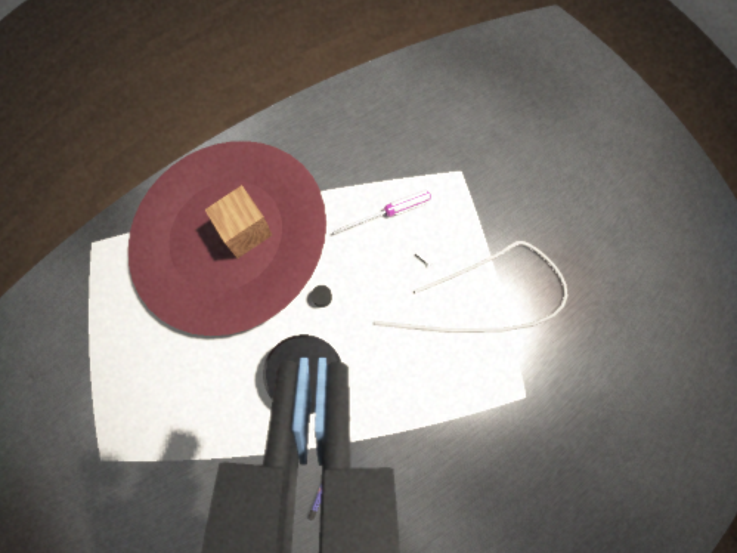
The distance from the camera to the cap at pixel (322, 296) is 408 millimetres.
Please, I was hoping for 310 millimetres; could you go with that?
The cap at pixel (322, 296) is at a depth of 408 millimetres.
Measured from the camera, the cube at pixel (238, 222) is 386 millimetres away.
